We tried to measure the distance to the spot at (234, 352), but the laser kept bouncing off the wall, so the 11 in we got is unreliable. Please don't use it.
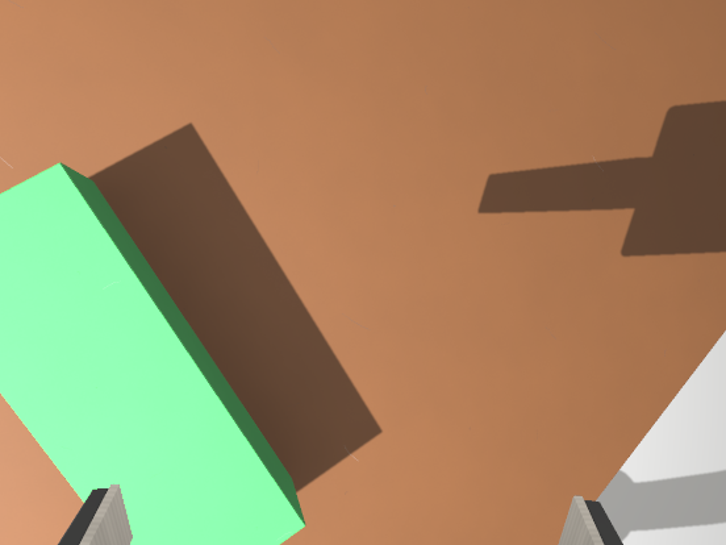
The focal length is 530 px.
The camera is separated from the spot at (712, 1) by 11.5 in.
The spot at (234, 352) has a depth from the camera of 9.2 in.
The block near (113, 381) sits 7 in from the camera.
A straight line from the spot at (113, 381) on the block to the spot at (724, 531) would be 52.8 in long.
